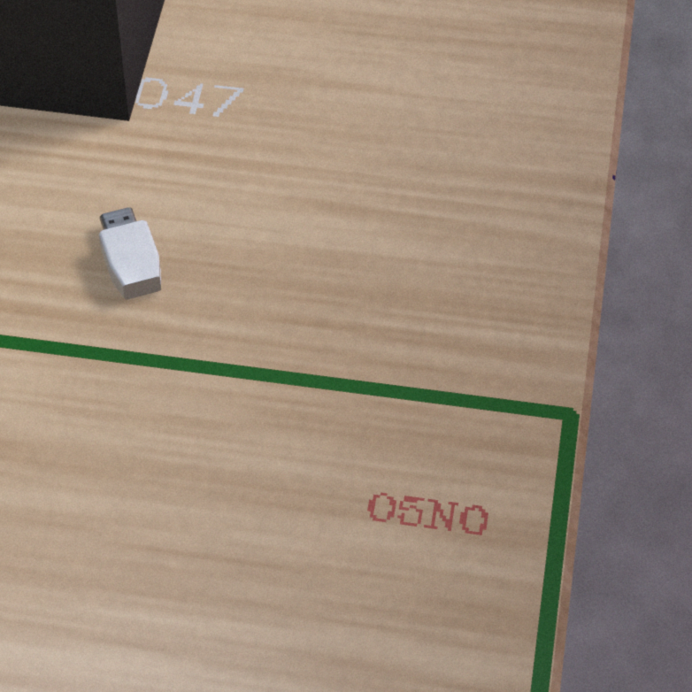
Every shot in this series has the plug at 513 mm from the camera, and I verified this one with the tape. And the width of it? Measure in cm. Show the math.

Depth = 51.3 cm (as stated)
Opposite edges: (105, 260), (154, 244)
Span in pixels = sqrt((154 - 105)^2 + (260 - 244)^2) = 52 px
Focal length: about 2200 px
True span = depth * span in pixels / focal length = 51.3 * 52 / 2200 = 1.2 cm
